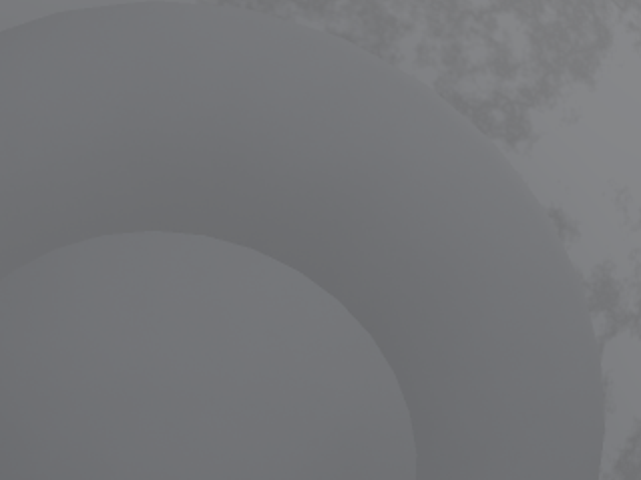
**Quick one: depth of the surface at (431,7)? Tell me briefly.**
The range from the camera to the surface at (431,7) is 14.9 centimetres.

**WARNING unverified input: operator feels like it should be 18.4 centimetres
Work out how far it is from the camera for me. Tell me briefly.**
Measured from the camera, the surface at (431,7) is 14.9 centimetres away.

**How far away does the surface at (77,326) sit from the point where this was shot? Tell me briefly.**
The z-distance from the camera to the surface at (77,326) is 13.5 centimetres.

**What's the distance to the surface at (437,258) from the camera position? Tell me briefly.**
The camera is separated from the surface at (437,258) by 14.1 centimetres.

